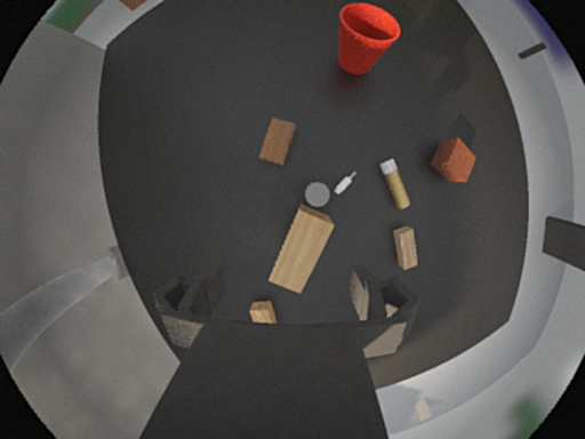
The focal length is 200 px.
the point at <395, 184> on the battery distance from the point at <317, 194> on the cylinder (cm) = 12.9
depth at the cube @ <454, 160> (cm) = 20.9
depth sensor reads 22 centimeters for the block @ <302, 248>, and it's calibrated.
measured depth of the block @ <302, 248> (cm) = 22
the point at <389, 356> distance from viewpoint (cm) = 31.5
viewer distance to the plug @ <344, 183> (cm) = 25.3
